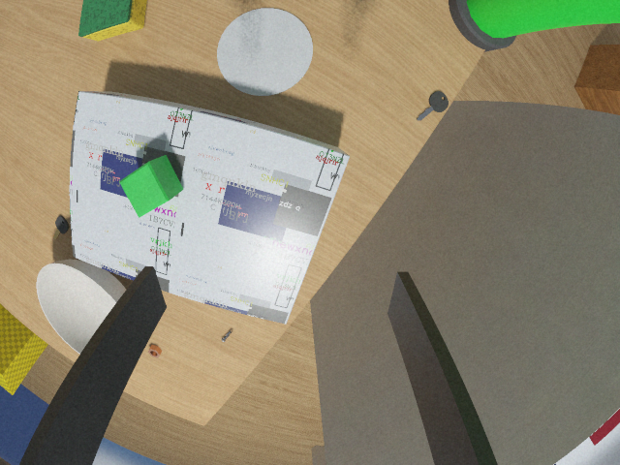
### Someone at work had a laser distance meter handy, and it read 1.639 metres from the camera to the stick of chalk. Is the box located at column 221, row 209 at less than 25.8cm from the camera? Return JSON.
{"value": true}

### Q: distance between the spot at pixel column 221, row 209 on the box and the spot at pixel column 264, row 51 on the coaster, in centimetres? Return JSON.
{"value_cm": 15.3}

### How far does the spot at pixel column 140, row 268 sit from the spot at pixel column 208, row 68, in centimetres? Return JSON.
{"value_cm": 21}

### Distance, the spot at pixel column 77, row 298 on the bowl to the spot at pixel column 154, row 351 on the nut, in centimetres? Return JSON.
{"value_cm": 14.9}

